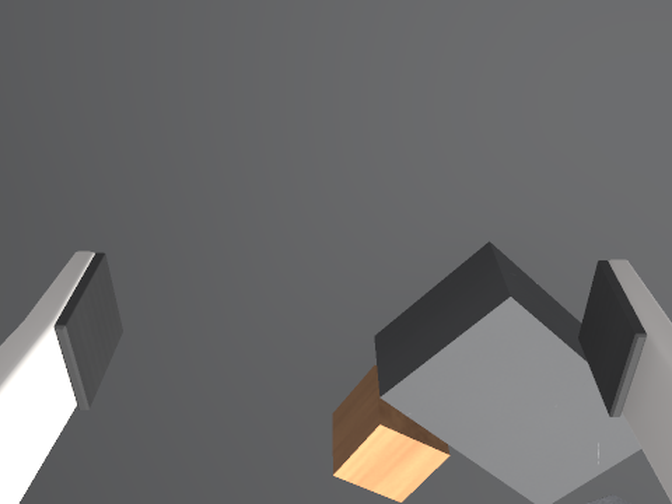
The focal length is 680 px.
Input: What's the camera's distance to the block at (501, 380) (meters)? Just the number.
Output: 0.161
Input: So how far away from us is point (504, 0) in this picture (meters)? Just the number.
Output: 0.137
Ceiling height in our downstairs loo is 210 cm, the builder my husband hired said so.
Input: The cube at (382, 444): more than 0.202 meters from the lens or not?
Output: Nope.
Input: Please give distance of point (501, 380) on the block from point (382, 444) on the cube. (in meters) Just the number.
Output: 0.035
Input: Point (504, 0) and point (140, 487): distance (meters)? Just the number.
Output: 0.174
